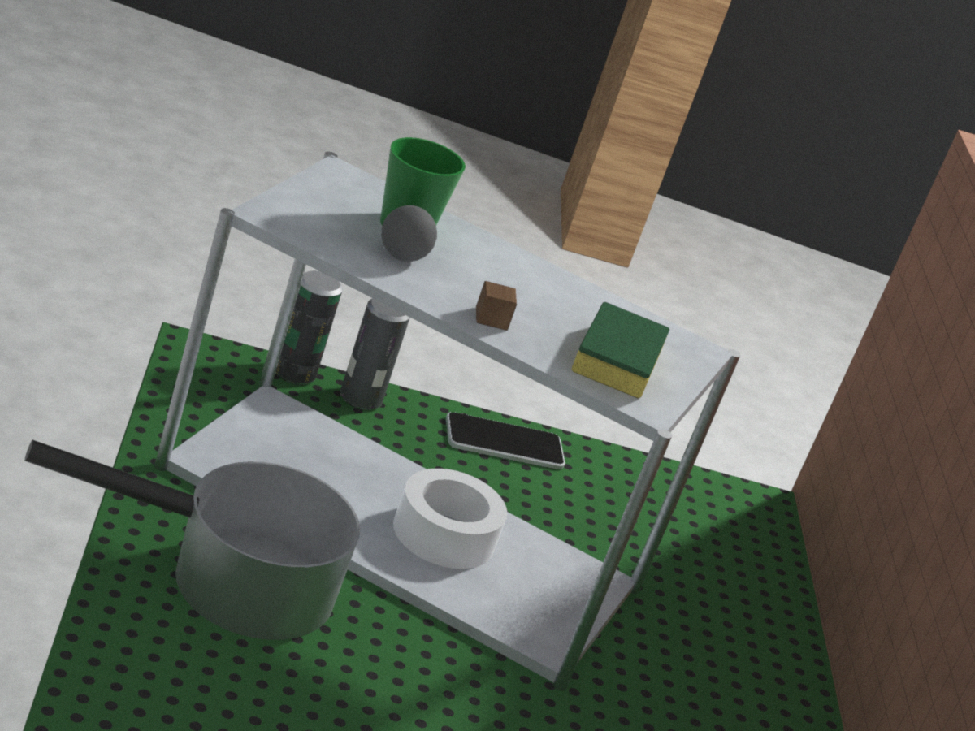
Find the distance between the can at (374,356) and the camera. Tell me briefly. 2.28 m from the camera.
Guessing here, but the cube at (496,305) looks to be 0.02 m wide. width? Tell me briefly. About 0.04 m across.
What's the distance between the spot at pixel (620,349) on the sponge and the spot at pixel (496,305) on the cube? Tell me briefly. Approximately 0.13 m.
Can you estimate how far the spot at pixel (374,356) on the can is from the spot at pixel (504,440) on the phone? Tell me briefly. Roughly 0.2 m.
